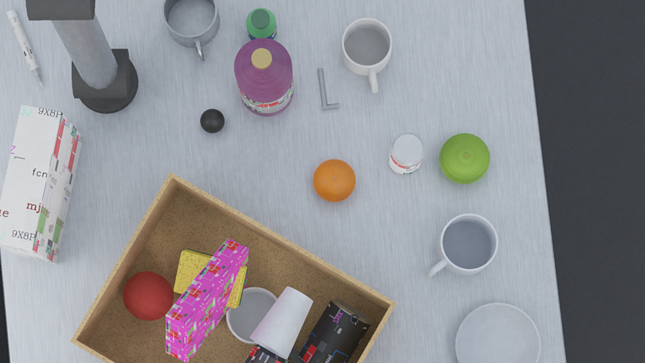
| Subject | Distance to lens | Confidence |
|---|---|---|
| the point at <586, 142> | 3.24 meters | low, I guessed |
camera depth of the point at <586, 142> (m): 4.34
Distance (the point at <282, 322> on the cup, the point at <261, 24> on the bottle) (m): 0.47
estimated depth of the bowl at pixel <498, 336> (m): 3.46
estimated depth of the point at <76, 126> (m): 3.5
